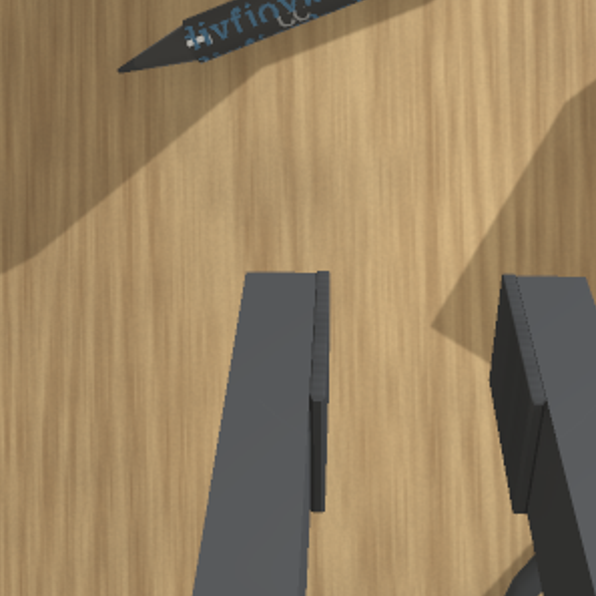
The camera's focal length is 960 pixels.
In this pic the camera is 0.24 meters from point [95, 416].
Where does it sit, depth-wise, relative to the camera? 0.24 meters
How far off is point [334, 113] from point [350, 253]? roughly 0.033 meters
